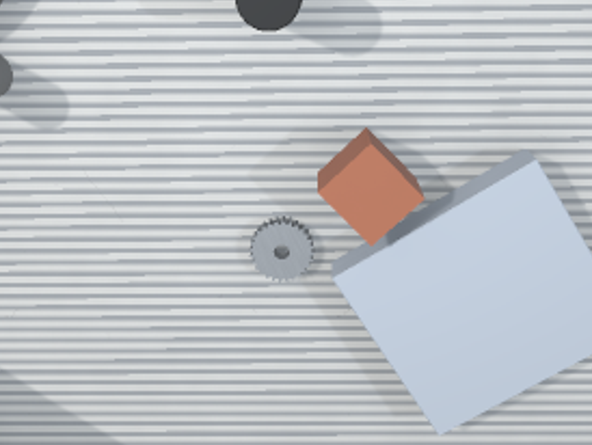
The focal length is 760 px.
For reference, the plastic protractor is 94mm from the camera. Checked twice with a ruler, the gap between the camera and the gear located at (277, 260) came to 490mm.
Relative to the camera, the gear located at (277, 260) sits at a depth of 490mm.
